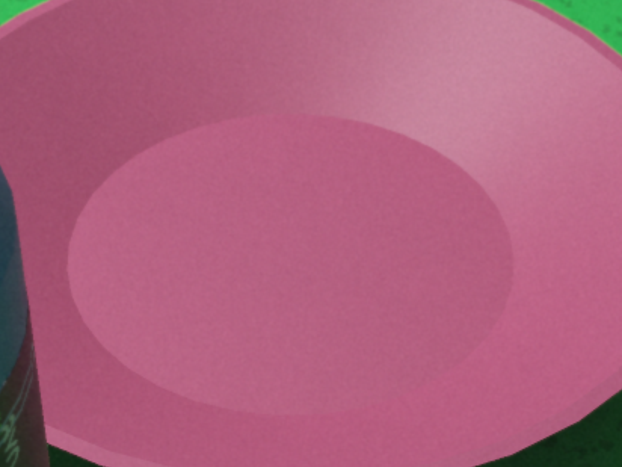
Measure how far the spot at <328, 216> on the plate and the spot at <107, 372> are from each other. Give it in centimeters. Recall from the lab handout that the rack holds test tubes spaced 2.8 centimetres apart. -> 5.7 centimetres
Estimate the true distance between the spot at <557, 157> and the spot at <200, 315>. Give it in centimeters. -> 7.5 centimetres
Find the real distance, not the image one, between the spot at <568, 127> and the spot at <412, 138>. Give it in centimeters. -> 3.1 centimetres
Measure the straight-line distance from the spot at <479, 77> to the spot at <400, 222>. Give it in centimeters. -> 3.8 centimetres
